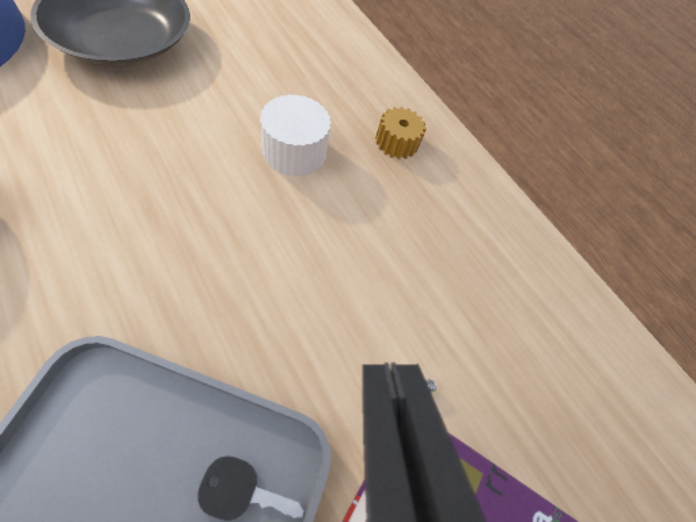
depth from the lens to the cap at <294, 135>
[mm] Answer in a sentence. The cap at <294, 135> sits about 205 mm away.
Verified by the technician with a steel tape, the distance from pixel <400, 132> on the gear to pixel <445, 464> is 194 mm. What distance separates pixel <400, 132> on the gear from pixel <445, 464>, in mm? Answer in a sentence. I get 194 mm.
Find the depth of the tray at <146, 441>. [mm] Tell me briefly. Depth: 146 mm.
